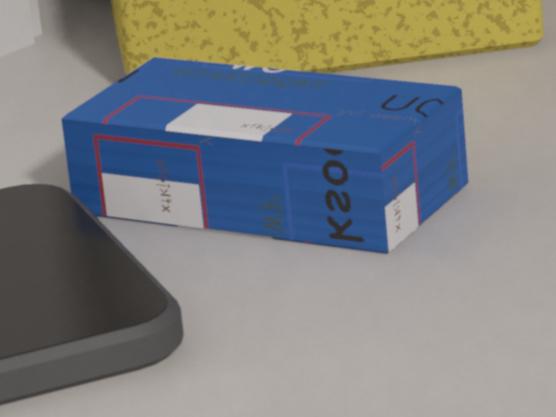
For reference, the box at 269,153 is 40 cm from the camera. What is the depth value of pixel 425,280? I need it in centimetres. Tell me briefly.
Measured from the camera, pixel 425,280 is 38.8 cm away.
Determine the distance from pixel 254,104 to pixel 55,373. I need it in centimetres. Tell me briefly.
A straight line from pixel 254,104 to pixel 55,373 would be 6.6 cm long.
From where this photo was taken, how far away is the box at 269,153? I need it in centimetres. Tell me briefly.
Along the camera's viewing axis, the box at 269,153 is 40 cm out.
